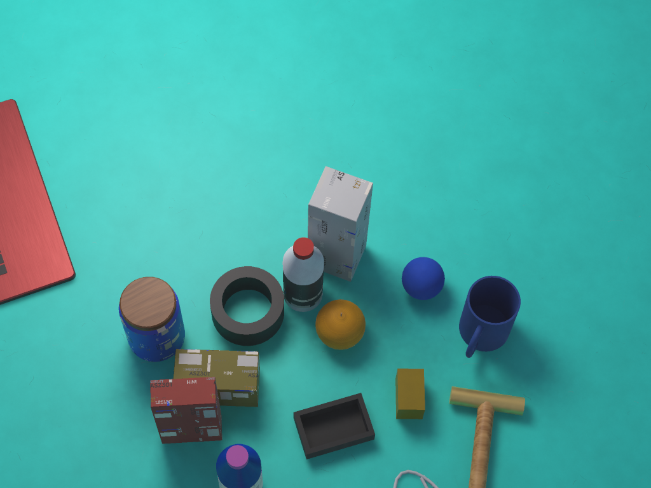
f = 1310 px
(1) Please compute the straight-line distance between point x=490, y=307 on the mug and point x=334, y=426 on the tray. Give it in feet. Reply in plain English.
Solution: Close to 1 foot.
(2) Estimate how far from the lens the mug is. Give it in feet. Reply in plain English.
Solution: I'd estimate 7 feet.
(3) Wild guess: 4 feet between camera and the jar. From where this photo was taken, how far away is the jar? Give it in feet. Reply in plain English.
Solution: Close to 6 feet.
